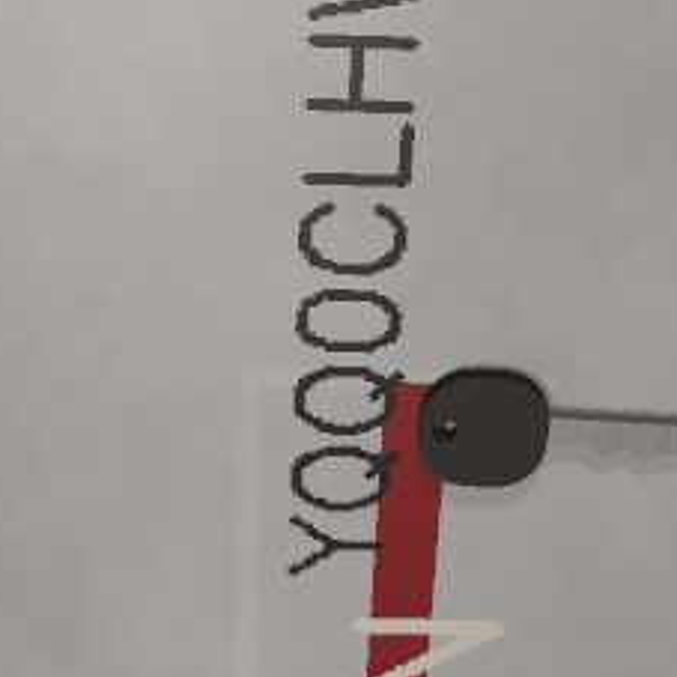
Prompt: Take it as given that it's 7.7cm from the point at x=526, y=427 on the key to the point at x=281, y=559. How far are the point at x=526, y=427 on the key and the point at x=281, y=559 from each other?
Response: 7.7cm.

